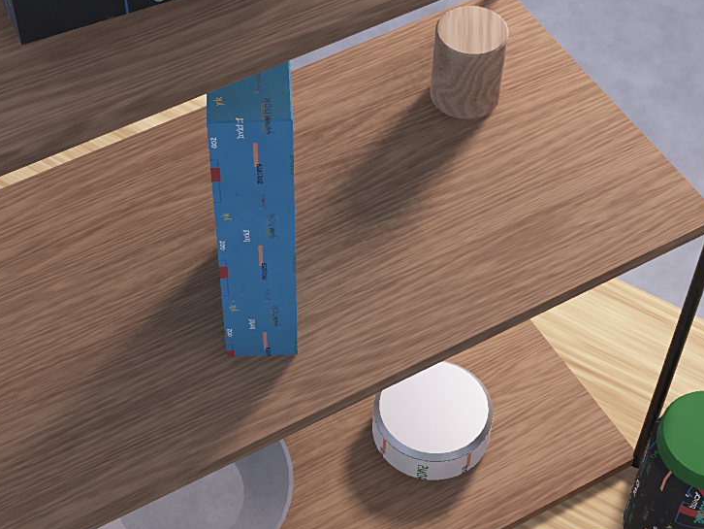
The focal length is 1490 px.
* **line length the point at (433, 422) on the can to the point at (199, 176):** 280 mm
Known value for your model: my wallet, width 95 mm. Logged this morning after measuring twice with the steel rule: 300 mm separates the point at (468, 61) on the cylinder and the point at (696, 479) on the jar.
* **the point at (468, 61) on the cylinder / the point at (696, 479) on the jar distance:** 300 mm
